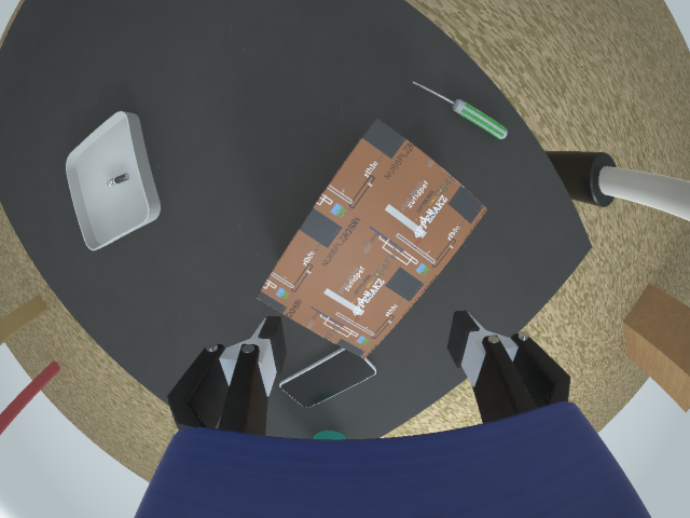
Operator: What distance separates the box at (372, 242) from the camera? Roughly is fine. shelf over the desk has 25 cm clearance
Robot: 22 cm
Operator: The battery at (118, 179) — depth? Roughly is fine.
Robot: 28 cm
